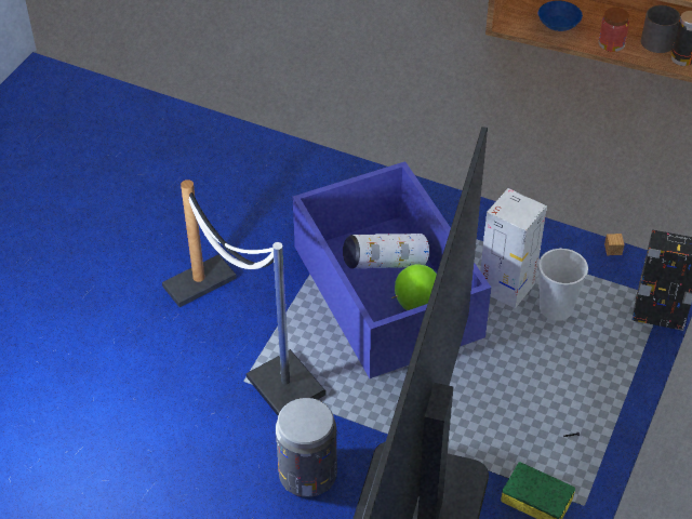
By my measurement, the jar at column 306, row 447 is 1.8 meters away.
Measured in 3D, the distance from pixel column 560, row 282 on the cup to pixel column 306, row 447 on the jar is 0.5 meters.
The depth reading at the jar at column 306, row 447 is 1.8 meters.
